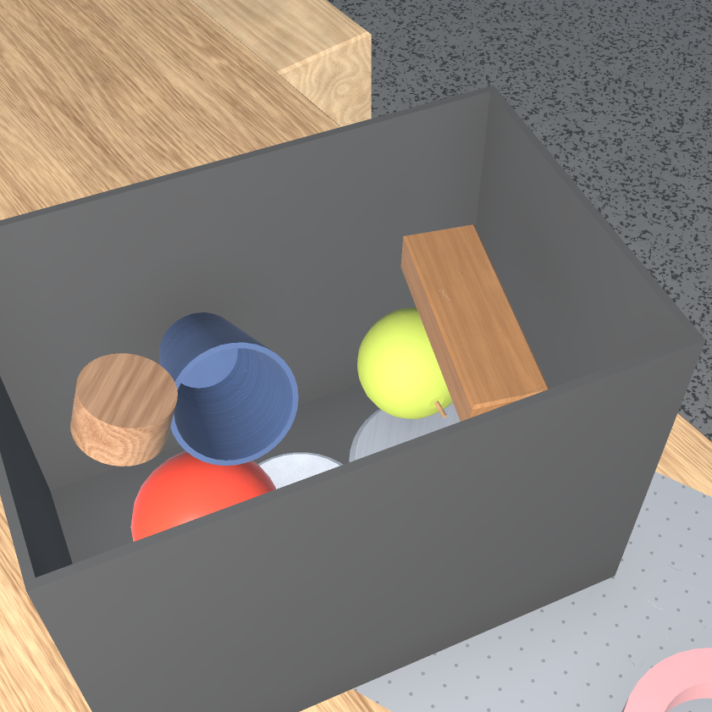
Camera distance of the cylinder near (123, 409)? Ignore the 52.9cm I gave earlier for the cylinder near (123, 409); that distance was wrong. I'd say 49.5cm.
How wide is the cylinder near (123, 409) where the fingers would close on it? 4.5cm
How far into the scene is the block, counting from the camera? About 54.1cm from the camera.
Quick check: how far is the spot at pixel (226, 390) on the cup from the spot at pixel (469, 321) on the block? About 15.5cm apart.
